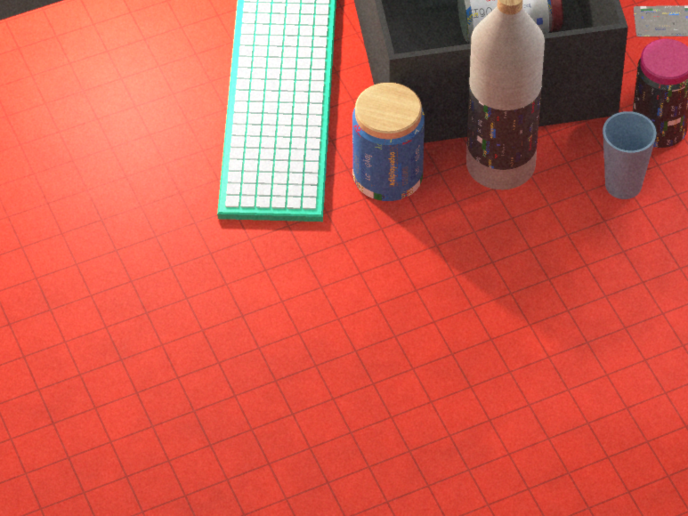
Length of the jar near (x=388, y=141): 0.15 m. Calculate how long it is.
0.15 m
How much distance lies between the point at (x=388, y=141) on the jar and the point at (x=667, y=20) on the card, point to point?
0.49 m
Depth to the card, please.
3.47 m
